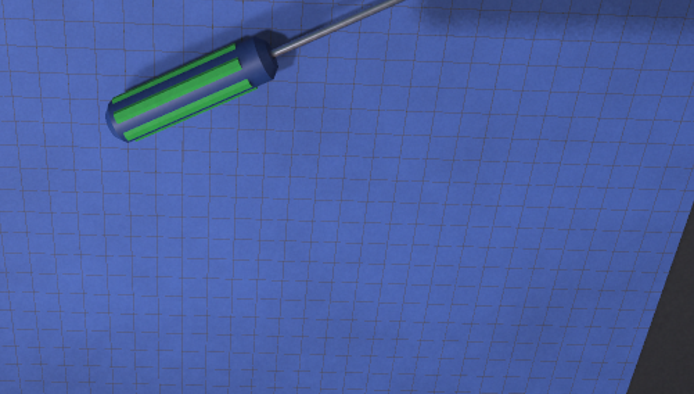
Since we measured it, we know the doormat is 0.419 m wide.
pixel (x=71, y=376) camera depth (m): 0.42
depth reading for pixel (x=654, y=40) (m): 0.347
